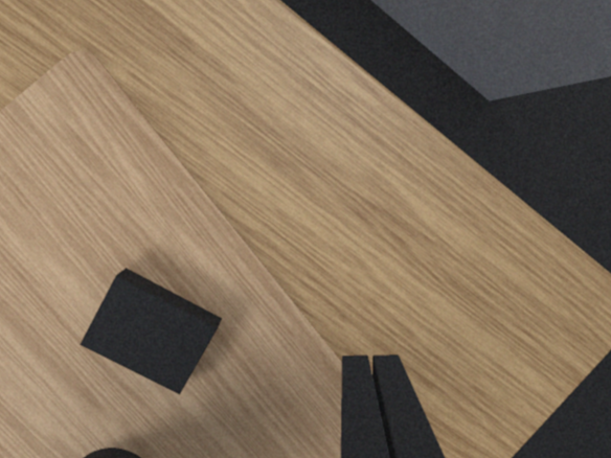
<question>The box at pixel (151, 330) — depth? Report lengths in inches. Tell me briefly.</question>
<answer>Roughly 13.8in from the viewpoint.</answer>
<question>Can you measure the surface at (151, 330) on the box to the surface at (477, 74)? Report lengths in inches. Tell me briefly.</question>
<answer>Around 37.8in, point to point.</answer>
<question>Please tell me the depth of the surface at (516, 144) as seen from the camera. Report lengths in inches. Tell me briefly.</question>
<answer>Looks like 47.1in.</answer>
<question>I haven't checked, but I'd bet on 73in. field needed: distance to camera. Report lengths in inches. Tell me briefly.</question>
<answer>47.1in.</answer>
